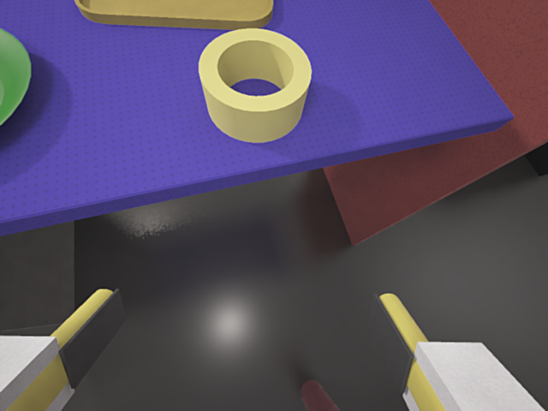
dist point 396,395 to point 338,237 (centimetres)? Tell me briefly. The distance is about 67.5 centimeters.
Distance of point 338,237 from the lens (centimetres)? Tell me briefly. Roughly 122.4 centimeters from the viewpoint.
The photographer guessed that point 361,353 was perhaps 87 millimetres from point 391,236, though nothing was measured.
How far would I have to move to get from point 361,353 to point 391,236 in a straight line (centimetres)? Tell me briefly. My estimate is 55.5 centimeters.
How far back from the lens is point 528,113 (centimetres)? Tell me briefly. Close to 42.4 centimeters.
